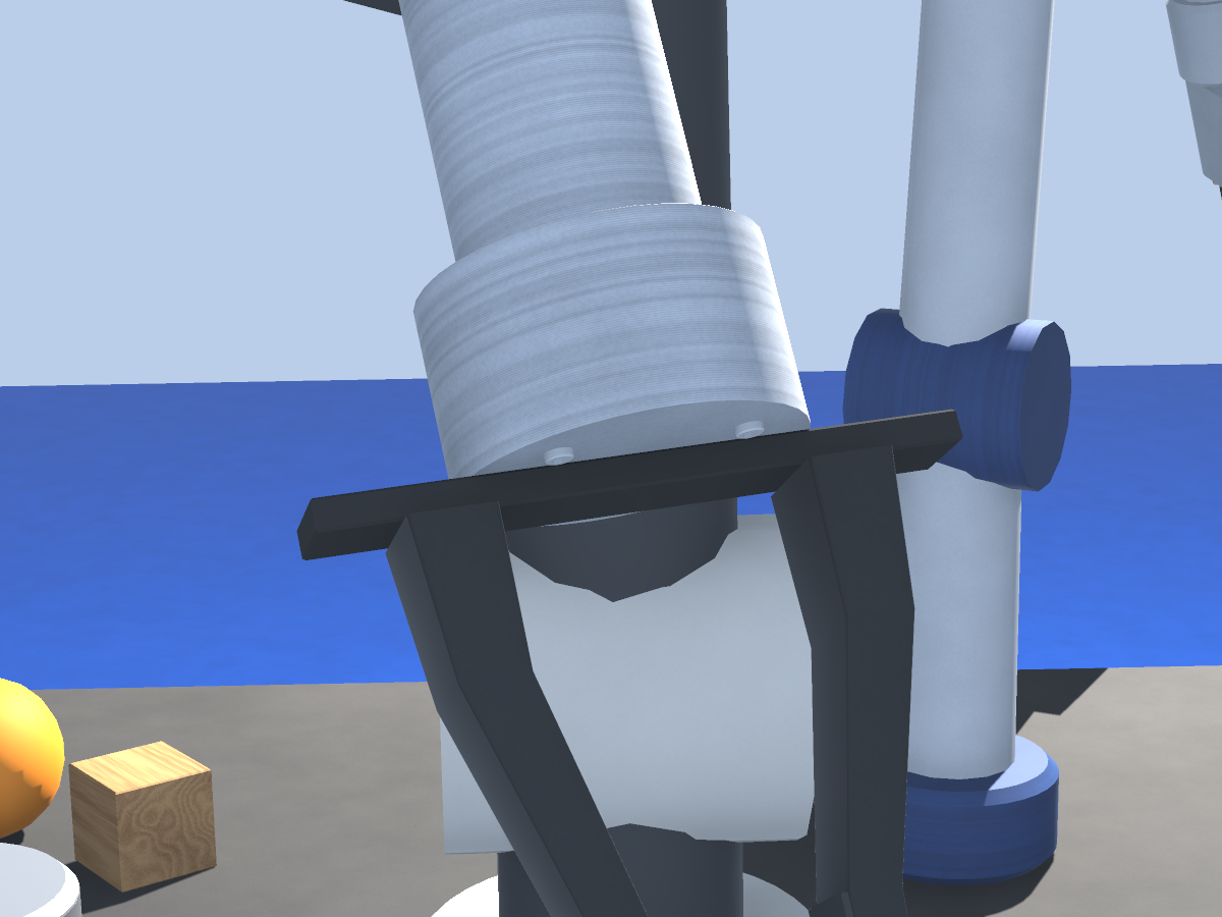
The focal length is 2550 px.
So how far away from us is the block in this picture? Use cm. 89.7 cm.
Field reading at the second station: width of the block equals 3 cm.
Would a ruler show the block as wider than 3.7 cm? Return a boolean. False
